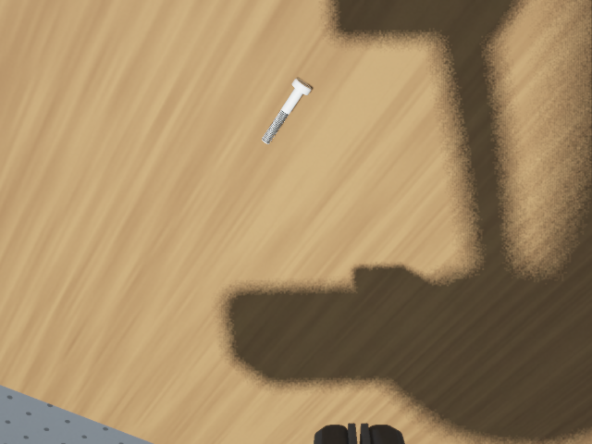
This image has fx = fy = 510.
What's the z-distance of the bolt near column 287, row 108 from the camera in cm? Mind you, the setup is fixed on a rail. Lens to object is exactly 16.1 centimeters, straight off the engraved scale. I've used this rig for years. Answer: 16.1 centimeters
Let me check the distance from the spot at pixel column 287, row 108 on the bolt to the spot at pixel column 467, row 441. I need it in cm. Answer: around 19.2 centimeters
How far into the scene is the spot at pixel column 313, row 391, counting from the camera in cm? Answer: around 23.3 centimeters
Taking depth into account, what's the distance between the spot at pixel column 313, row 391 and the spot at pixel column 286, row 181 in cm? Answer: around 10.7 centimeters
